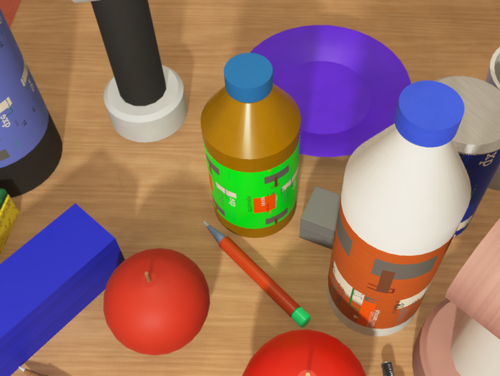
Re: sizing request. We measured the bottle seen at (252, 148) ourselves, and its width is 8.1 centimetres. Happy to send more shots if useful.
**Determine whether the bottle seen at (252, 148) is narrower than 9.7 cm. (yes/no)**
Yes

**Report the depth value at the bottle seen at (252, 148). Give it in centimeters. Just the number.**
49.6

